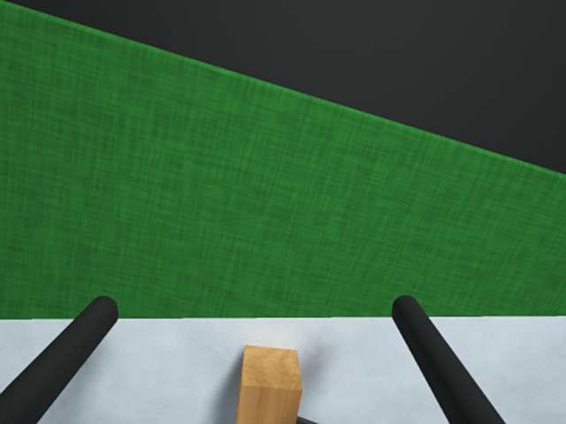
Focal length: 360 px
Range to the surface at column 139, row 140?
15.9 centimeters

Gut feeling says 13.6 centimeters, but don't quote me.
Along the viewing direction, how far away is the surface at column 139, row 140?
15.9 centimeters

